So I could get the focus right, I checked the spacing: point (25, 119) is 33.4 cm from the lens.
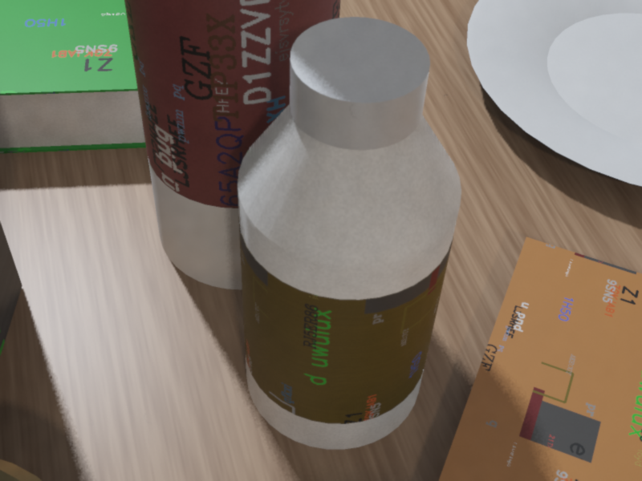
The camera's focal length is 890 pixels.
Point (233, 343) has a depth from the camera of 28.8 cm.
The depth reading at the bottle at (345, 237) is 19.9 cm.
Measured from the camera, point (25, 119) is 33.4 cm away.
